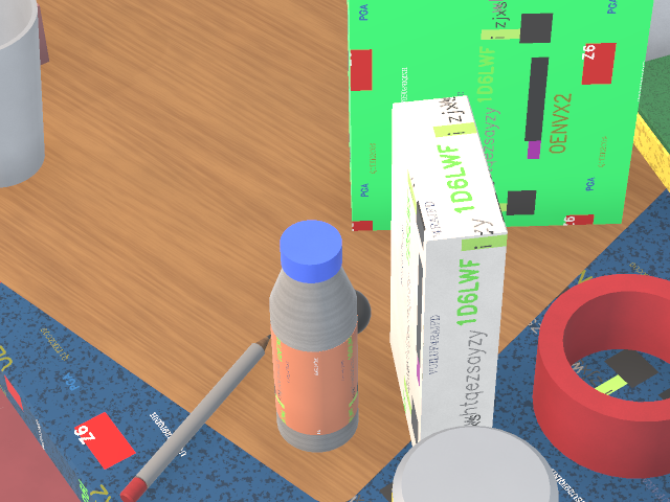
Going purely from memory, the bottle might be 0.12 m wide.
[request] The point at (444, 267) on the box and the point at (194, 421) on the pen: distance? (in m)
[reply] They're about 0.201 m apart.
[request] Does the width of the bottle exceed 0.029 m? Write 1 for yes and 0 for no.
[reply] 1
